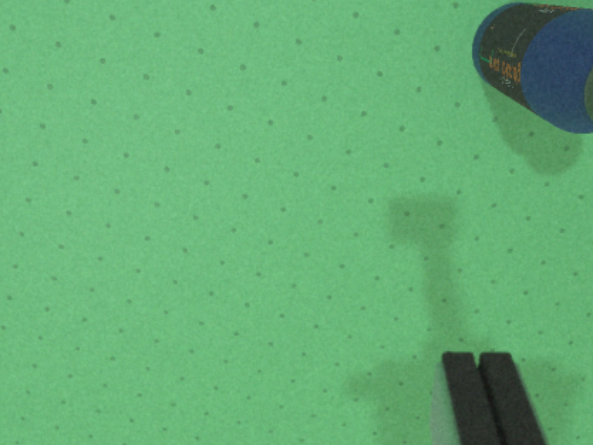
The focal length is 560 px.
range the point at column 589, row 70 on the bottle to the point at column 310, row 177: 16.9 cm
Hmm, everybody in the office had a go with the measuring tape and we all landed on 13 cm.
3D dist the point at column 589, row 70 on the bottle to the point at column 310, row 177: 13 cm
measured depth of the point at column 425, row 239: 25 cm
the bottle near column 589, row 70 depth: 13 cm
